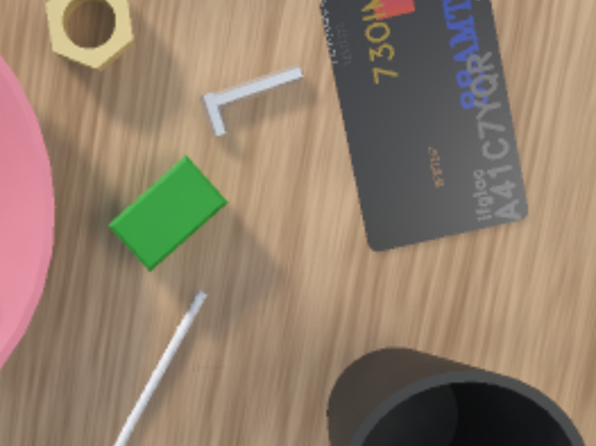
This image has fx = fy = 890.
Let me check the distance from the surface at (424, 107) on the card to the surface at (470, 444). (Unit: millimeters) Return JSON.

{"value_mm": 112}

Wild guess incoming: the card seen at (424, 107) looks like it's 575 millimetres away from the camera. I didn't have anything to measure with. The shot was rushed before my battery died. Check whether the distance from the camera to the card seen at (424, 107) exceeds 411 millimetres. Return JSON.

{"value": false}

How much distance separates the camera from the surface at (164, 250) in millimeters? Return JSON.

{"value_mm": 284}

